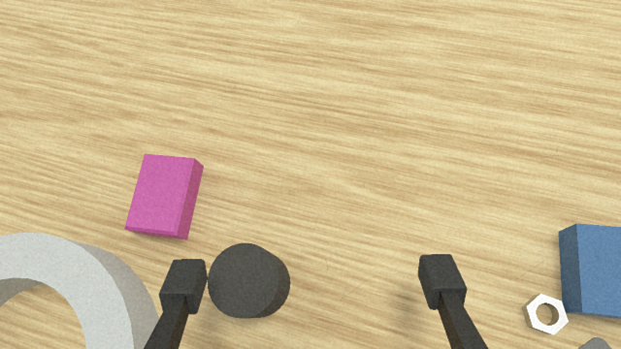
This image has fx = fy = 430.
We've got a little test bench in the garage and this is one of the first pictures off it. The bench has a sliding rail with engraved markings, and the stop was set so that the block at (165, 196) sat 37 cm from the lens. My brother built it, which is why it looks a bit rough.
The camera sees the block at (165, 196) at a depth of 37 cm.
